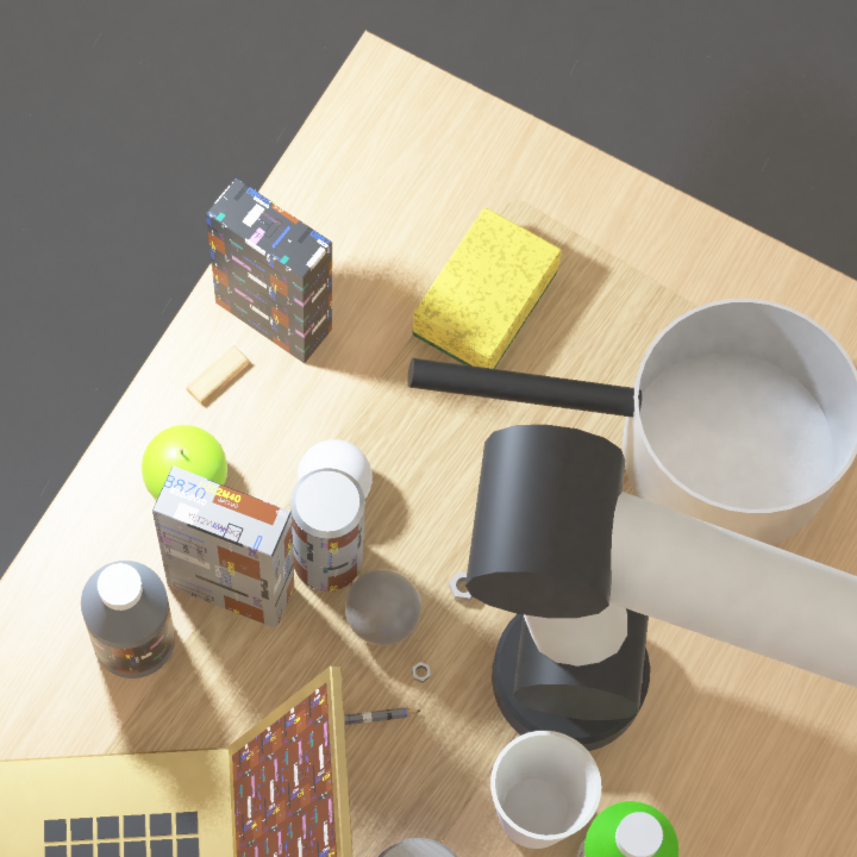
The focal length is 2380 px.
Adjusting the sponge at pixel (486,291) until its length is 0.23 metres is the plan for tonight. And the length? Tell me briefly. Around 0.12 metres, longest side.
